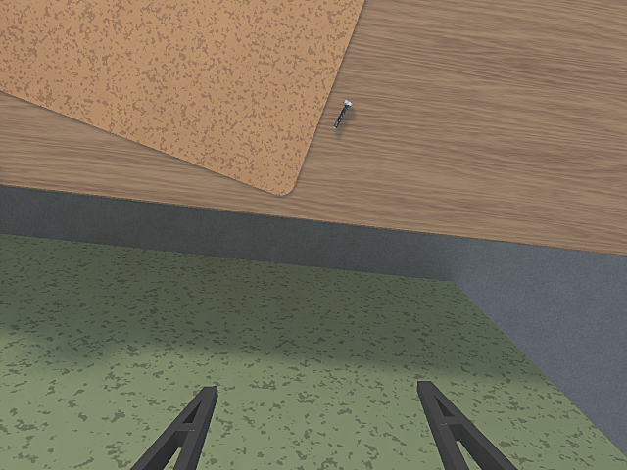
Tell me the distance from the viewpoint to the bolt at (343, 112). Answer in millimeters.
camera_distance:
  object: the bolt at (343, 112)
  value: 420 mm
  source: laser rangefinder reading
Depth: 420 mm.
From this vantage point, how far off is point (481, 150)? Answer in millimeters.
441 mm.
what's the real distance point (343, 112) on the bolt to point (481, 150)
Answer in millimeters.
Straight line: 145 mm.
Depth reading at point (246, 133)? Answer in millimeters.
The depth is 426 mm.
